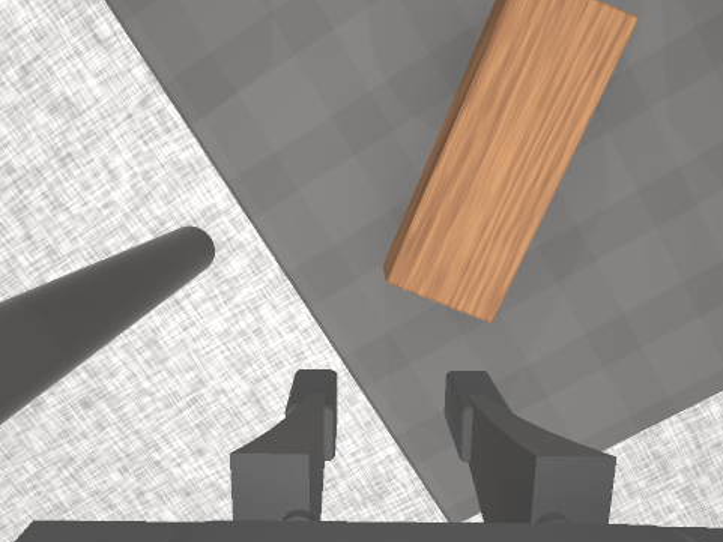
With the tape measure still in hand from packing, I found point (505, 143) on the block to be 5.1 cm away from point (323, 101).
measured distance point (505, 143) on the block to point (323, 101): 5.1 cm
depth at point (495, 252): 11.7 cm
